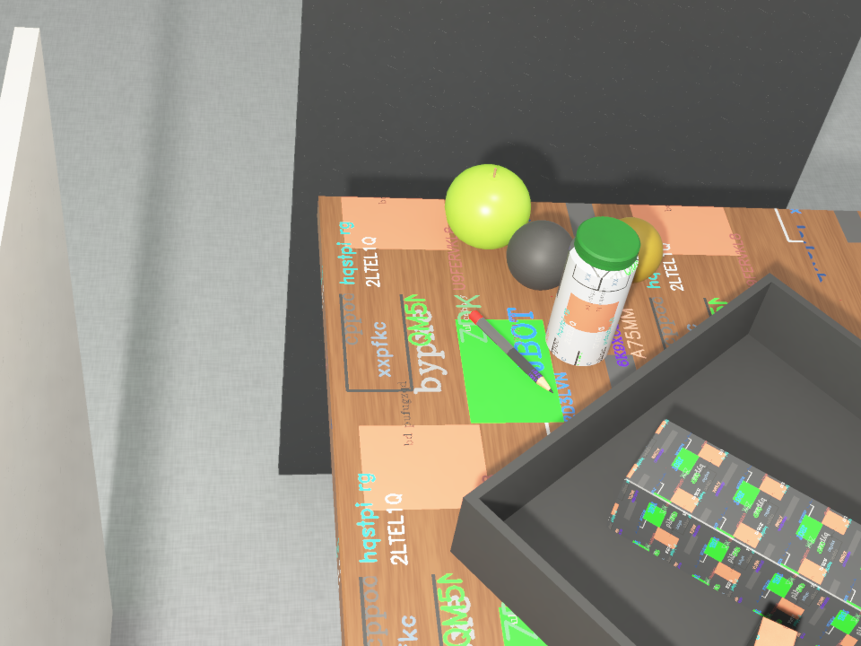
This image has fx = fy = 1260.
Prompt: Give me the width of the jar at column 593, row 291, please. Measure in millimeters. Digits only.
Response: 58

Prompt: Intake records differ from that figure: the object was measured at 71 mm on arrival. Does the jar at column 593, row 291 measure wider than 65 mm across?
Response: yes

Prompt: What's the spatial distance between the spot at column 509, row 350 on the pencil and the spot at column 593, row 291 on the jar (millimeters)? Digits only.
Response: 133

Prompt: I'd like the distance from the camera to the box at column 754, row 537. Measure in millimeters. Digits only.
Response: 1180

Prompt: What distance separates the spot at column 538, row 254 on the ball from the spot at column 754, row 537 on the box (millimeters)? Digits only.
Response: 416

